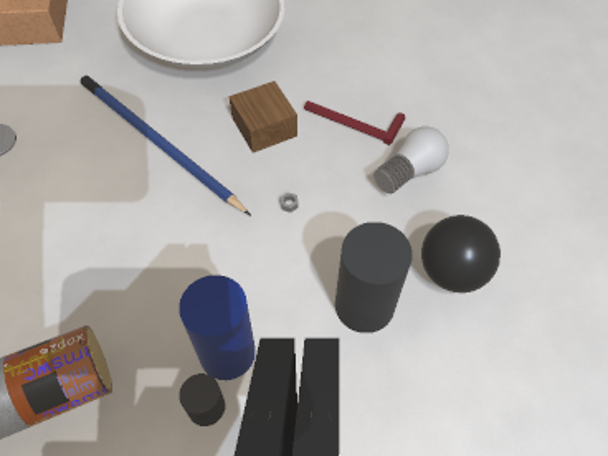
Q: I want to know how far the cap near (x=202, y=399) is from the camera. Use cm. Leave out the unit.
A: 26.1
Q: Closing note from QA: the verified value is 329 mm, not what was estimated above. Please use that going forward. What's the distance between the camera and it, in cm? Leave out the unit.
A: 32.9
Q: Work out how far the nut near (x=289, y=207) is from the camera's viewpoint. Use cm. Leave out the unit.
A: 42.2
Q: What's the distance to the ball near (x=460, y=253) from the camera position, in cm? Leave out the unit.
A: 35.7
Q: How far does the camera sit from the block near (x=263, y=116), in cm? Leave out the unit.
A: 44.1
